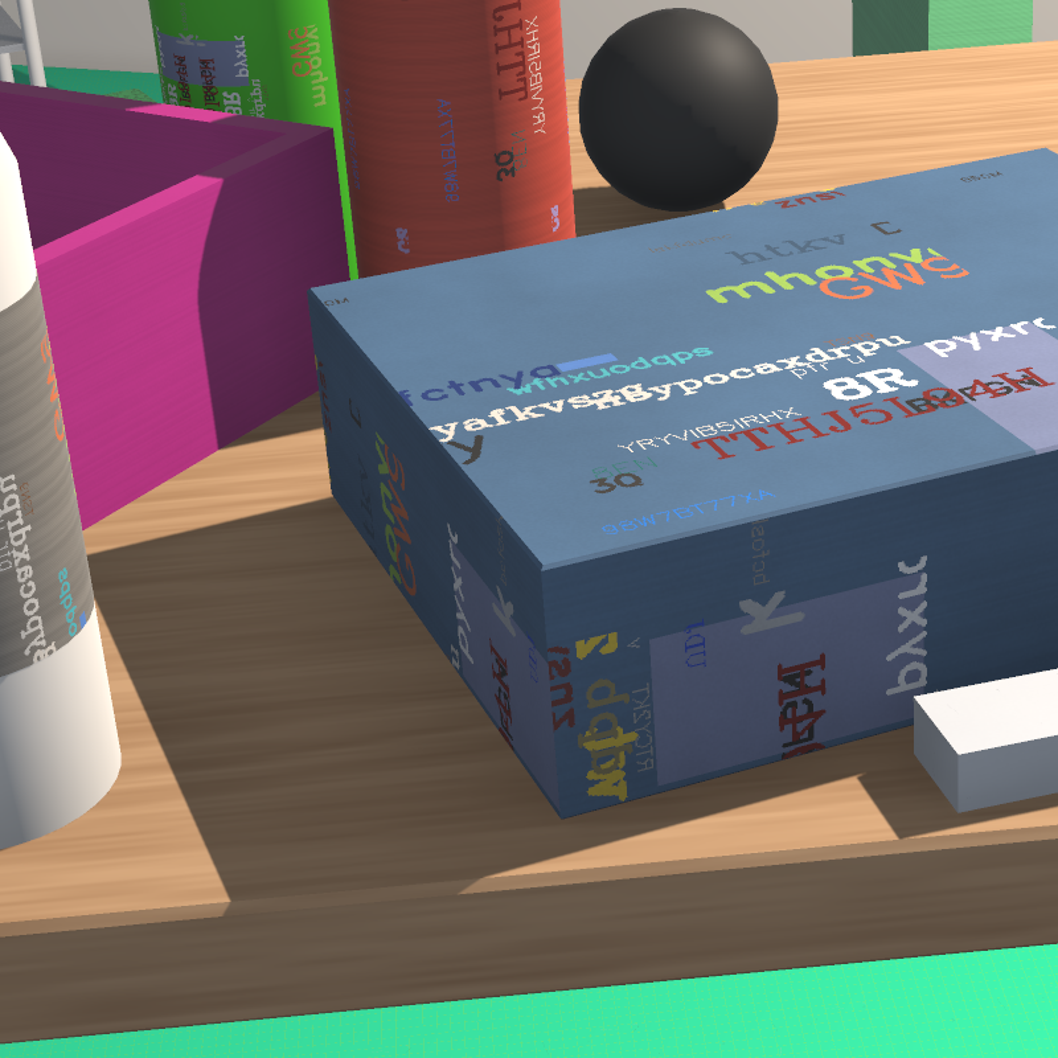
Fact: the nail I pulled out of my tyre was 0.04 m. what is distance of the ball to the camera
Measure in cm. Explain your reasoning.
Physical size ≈ 6.7 cm
Edge pixels: (607, 181), (749, 39)
Size in pixels = √((749 - 607)² + (181 - 39)²) = 201 px
Focal length ≈ 2410 px
Distance from the camera = focal length × physical size / size in pixels = 2410 × 6.7 / 201 = 80.3 cm
